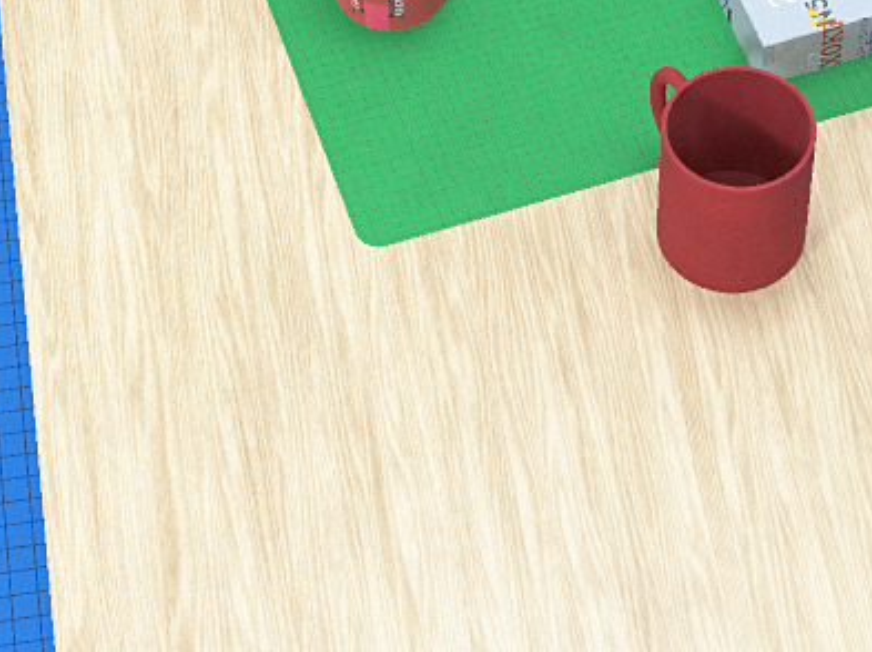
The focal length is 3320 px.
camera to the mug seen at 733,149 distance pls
1.98 m

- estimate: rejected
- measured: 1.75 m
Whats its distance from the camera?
1.75 m

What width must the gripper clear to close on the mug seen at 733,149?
0.08 m

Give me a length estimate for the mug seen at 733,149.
0.12 m

